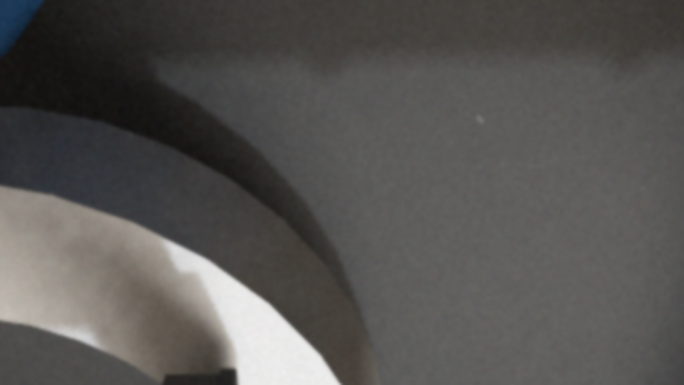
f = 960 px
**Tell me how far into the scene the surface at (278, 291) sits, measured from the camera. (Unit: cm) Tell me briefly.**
Estimated at 12.8 cm.

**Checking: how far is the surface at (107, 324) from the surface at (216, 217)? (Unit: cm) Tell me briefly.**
~2 cm

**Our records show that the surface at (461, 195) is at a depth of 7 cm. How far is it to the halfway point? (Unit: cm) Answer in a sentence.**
It works out to 3.5 cm.

